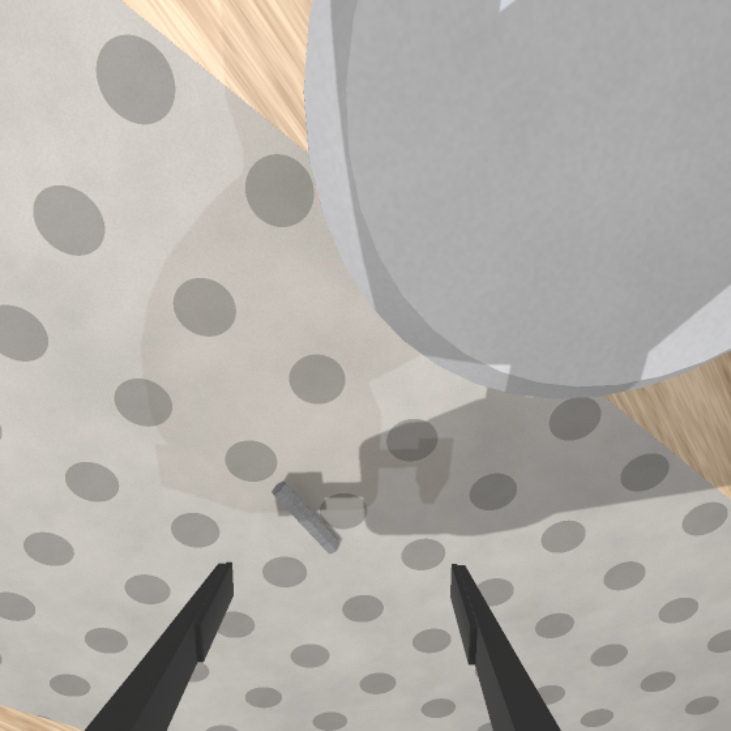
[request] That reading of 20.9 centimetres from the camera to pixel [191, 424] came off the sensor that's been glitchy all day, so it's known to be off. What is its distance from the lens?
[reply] 19.5 centimetres.
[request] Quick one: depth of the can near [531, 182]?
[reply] 4.3 centimetres.
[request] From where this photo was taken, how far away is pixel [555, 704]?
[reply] 30.8 centimetres.
